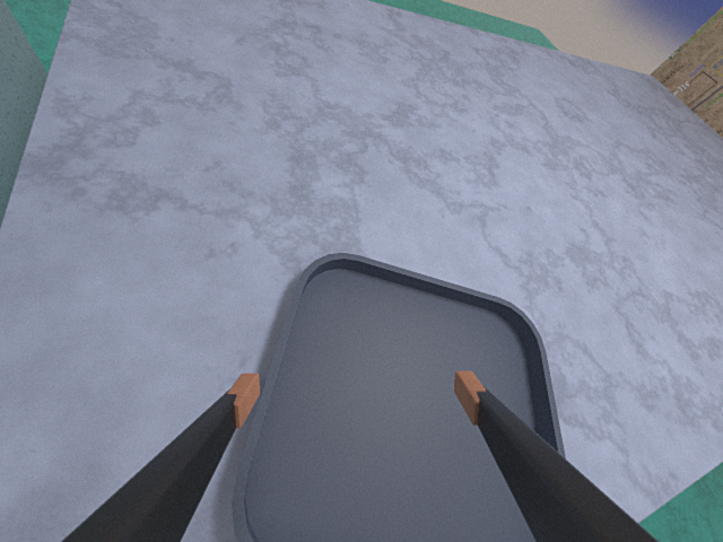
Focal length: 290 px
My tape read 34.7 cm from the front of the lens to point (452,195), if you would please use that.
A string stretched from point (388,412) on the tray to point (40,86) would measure 78.9 cm.
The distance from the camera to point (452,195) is 34.7 cm.
